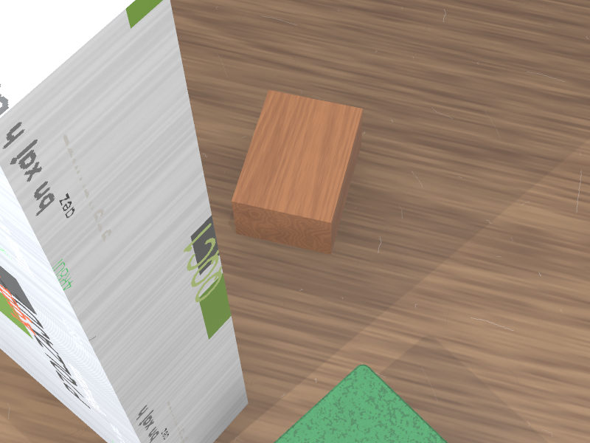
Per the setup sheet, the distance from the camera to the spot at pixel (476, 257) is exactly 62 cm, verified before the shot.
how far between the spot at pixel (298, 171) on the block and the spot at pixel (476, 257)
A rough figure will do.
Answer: 12 cm
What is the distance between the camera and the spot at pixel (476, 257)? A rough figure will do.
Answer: 62 cm
